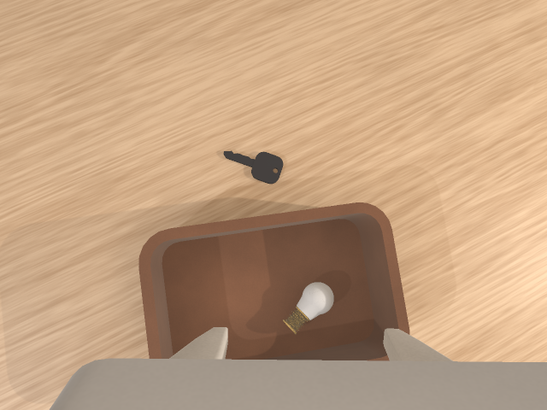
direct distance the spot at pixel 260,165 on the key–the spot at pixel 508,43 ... 235 mm
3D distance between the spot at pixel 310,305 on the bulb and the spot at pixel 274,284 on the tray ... 33 mm
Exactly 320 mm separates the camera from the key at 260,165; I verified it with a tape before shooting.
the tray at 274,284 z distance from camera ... 312 mm
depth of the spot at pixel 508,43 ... 358 mm
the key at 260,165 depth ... 320 mm
